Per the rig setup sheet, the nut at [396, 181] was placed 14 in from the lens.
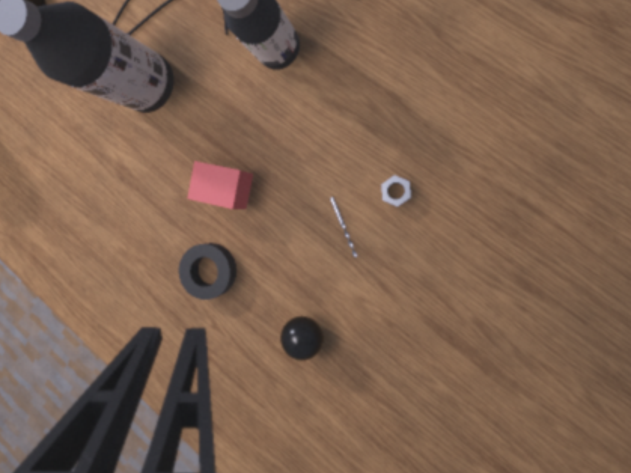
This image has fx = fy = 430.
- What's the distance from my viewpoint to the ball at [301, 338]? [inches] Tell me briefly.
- That's 14 in.
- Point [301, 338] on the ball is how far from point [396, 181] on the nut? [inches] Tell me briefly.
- It comes to 6 in.
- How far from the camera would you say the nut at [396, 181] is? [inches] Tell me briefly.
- I'll go with the given 14 in.
